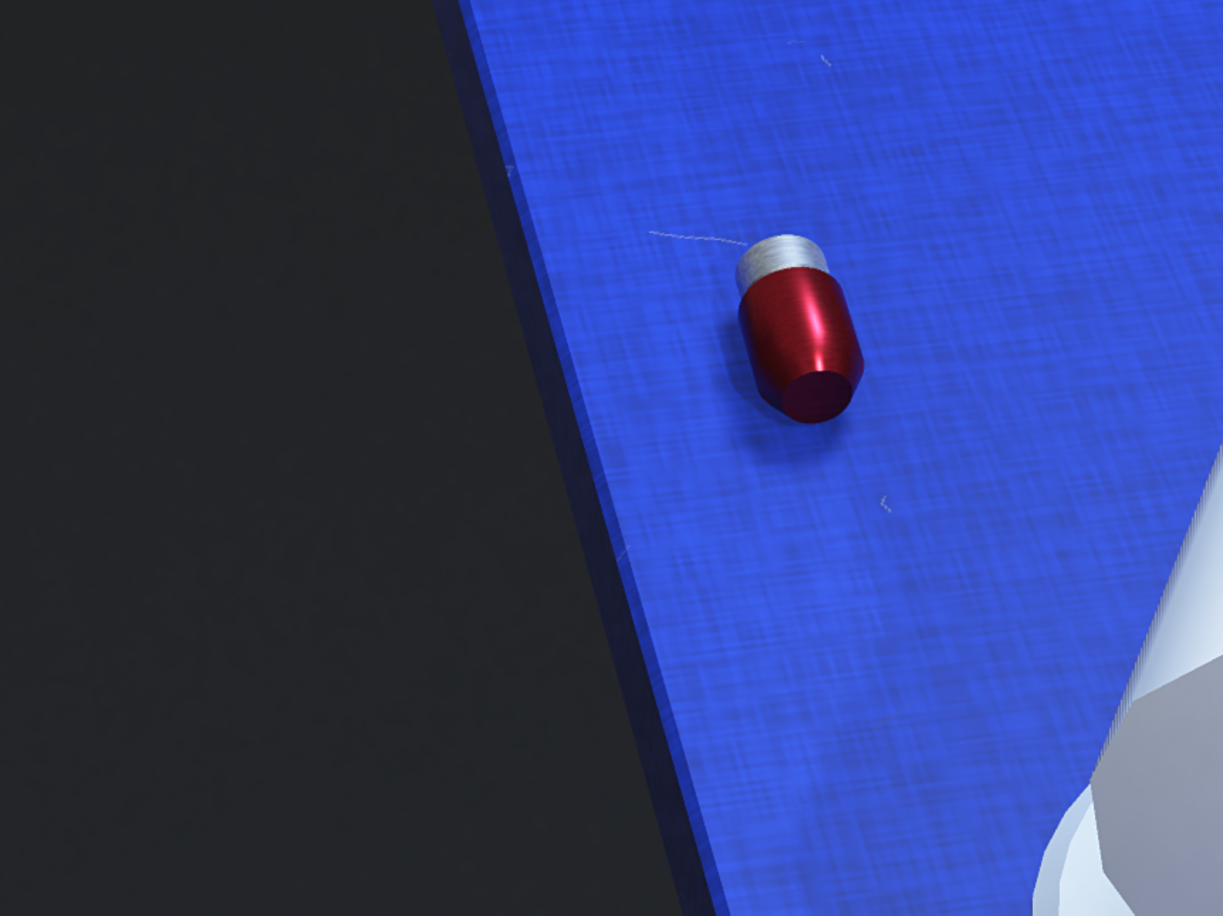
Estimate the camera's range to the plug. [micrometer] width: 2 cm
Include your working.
Physical size = 2.0 cm (as stated)
Endpoints: (747, 345), (848, 314)
Apparent size = √((848 − 747)² + (345 − 314)²) = 106 px
Focal length ≈ 4380 px
Depth = focal length × physical size / apparent size = 4380 × 2.0 / 106 = 82.6 cm
